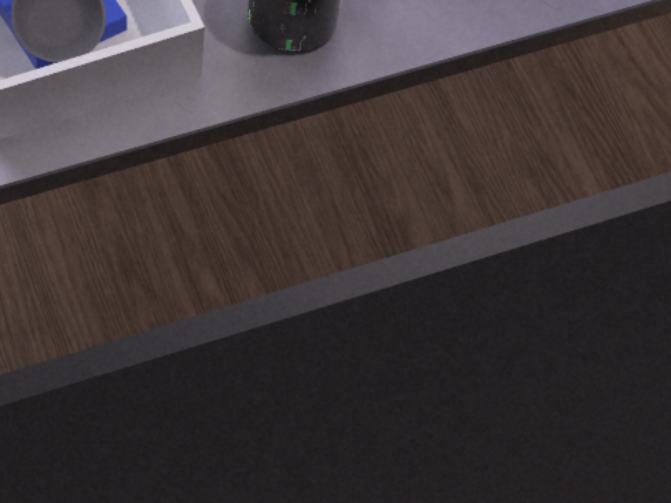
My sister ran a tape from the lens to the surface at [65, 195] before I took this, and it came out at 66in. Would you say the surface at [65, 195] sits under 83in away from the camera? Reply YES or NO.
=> YES
